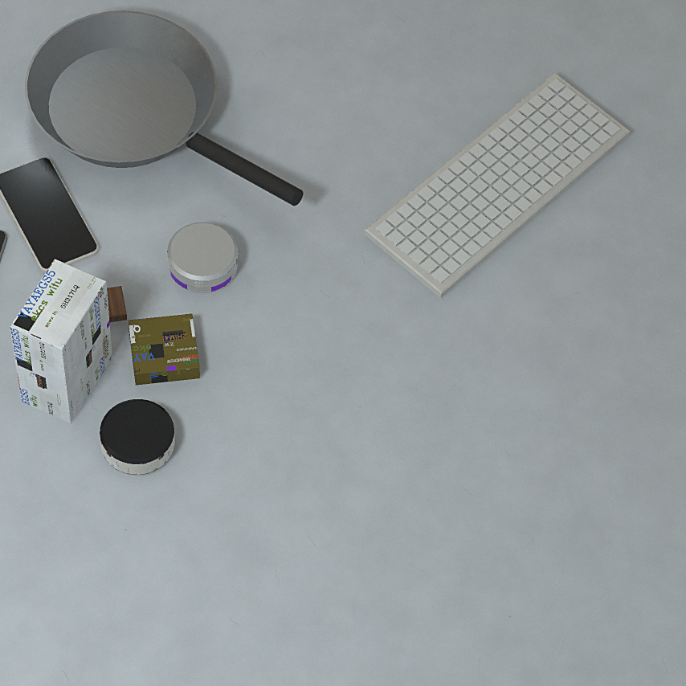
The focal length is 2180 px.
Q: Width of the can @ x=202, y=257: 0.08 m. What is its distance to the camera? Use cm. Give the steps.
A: True size = 8.0 cm (as stated)
Edge pixels: (167, 257), (237, 257)
Apparent size = 237 - 167 = 70 px
Depth = focal length · true size / apparent size = 2180 · 8.0 / 70 = 249.1 cm
